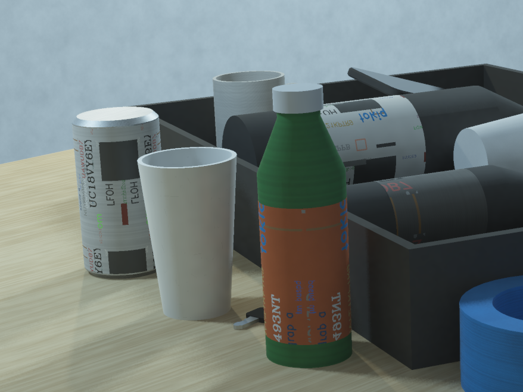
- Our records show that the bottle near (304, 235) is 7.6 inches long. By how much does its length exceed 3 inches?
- 4.6 inches
